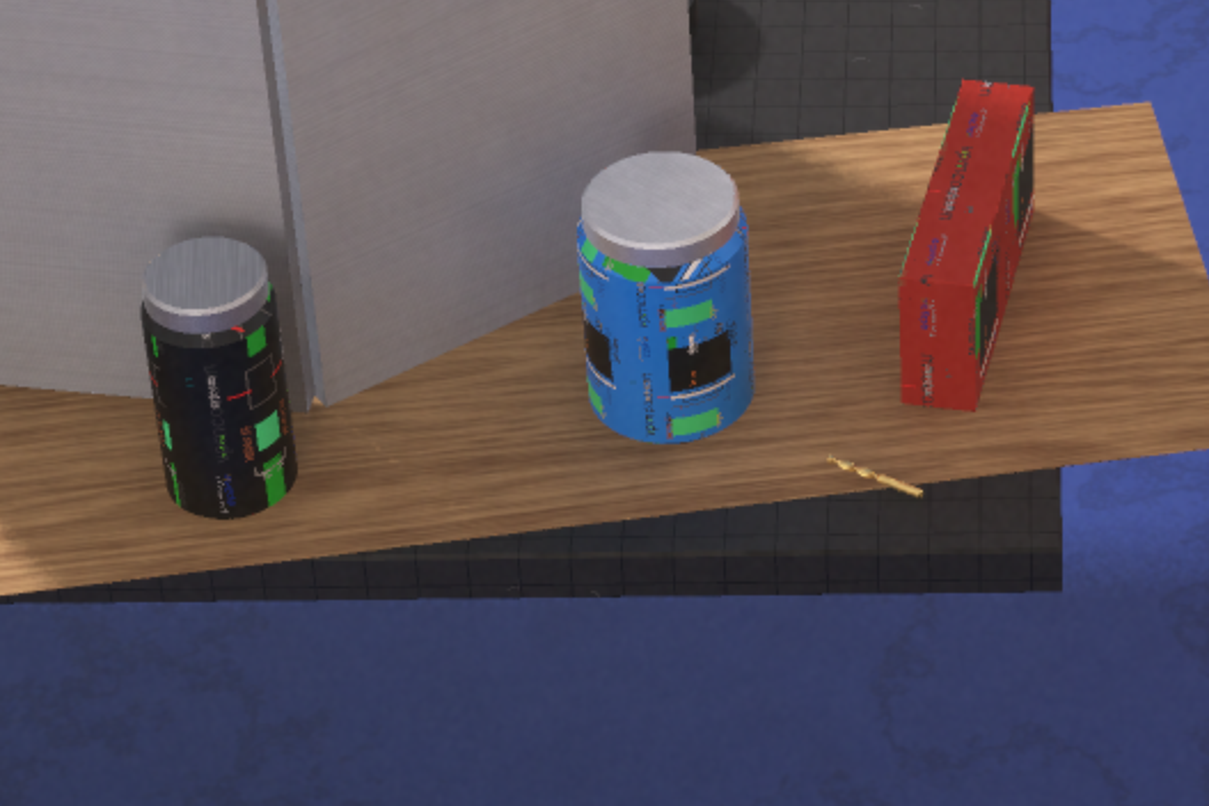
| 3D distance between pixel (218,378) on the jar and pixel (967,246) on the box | 1.2 feet |
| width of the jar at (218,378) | 0.2 feet |
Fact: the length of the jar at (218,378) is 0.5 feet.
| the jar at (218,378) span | 0.5 feet |
